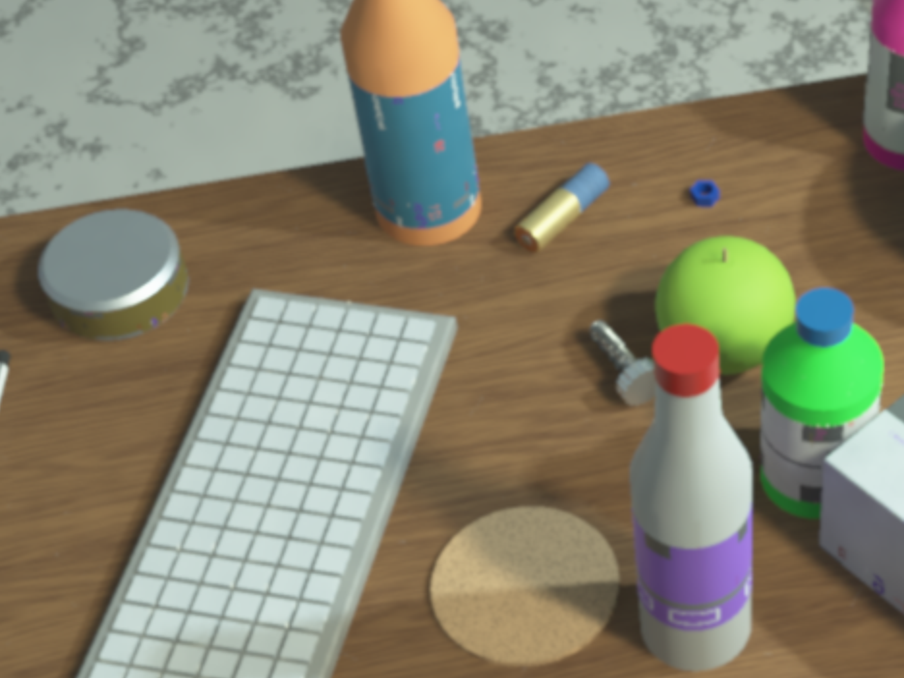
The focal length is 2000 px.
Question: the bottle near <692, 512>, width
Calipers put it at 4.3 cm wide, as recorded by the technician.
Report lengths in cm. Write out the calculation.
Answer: Real span = 4.3 cm (your figure)
No estimate is needed, so the answer is 4.3 cm.
